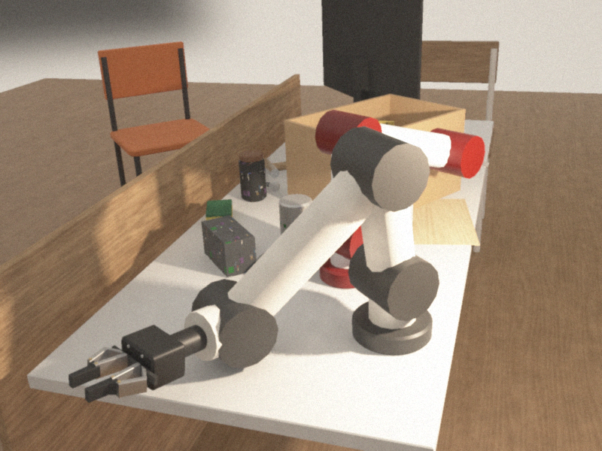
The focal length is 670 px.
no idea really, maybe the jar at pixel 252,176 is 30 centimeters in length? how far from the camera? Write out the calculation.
Physical size ~ 13.5 cm
Edge pixels: (250, 150), (254, 202)
Size in pixels = sqrt((254 - 250)**2 + (202 - 150)**2) = 52 px
Distance = focal length * physical size / size in pixels = 670 * 13.5 / 52 = 173.9 cm
